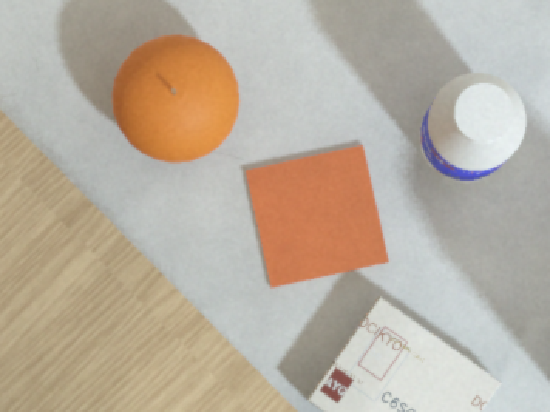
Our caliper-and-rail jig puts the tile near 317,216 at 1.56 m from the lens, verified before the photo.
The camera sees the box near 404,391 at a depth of 1.53 m.
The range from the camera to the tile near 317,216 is 1.56 m.
